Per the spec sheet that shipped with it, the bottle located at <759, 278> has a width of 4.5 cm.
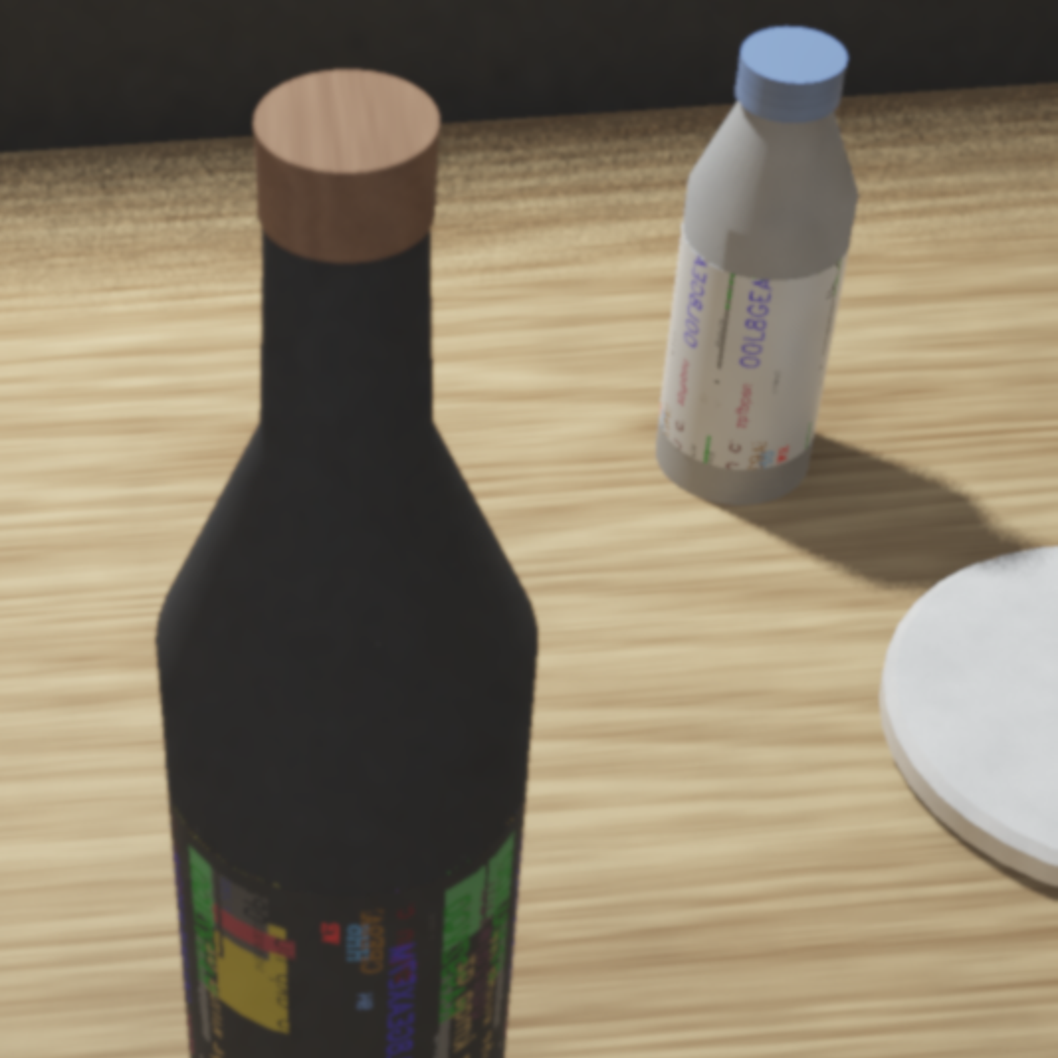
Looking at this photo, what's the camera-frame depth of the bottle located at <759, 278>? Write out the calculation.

True span: about 4.5 cm (from the question)
Opposite edges: (680, 254), (843, 277)
Span in pixels = sqrt((843 - 680)^2 + (277 - 254)^2) = 165 px
Focal length: about 2360 px
Distance from the camera = focal length * true span / span in pixels = 2360 * 4.5 / 165 = 64.4 cm
